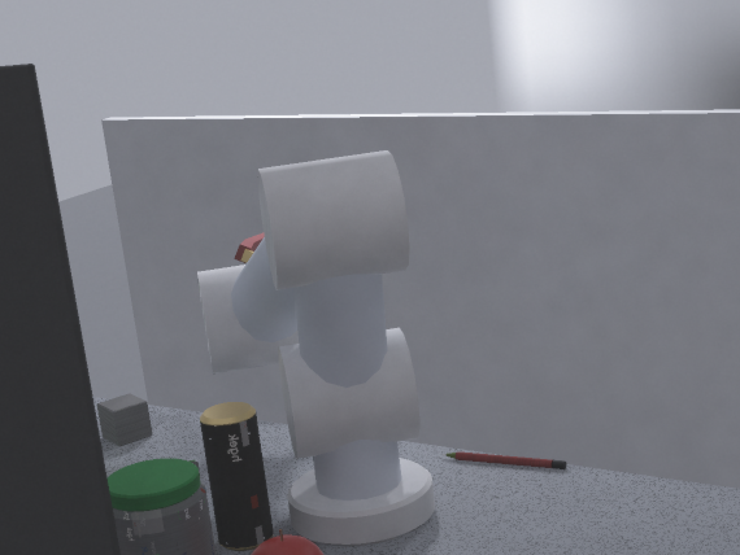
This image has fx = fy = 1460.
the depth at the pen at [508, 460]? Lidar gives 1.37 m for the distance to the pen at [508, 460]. 1.37 m
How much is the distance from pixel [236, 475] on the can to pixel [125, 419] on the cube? 0.34 m
